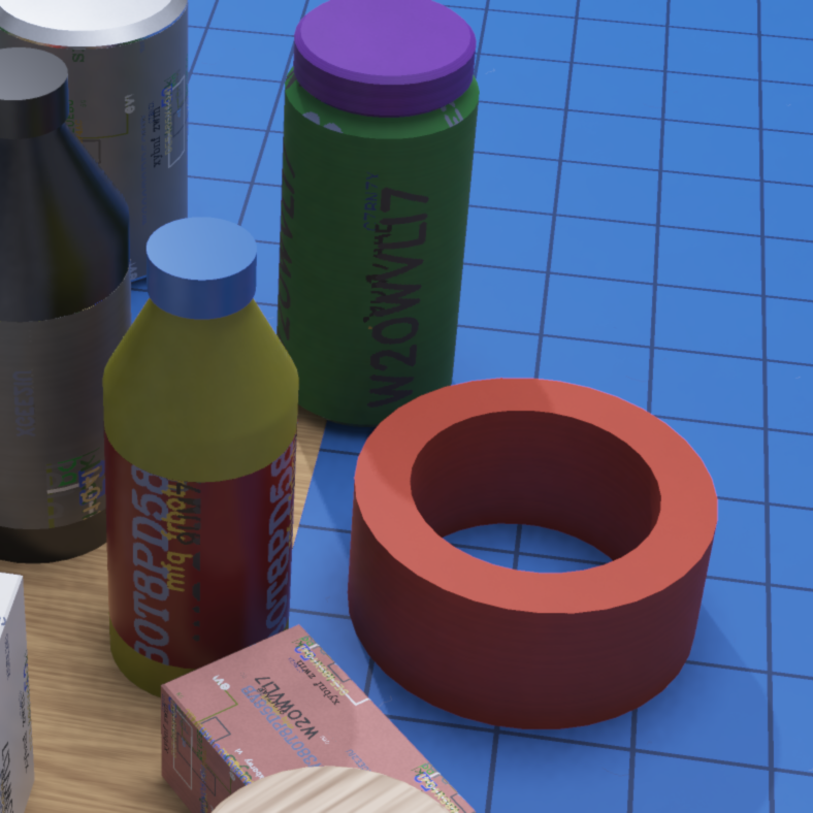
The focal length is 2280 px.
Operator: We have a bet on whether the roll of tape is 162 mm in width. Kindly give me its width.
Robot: About 106 mm
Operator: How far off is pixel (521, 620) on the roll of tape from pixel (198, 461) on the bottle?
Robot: About 107 mm
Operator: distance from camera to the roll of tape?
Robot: About 653 mm
